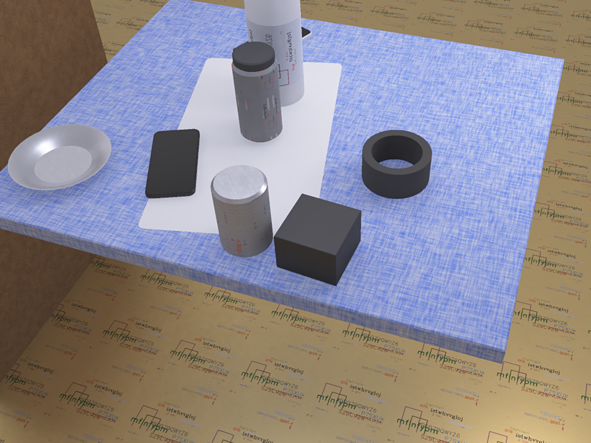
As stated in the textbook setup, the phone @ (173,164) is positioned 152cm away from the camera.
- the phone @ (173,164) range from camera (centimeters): 152
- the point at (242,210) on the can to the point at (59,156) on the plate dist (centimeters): 55
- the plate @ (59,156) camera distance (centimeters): 157
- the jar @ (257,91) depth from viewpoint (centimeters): 147
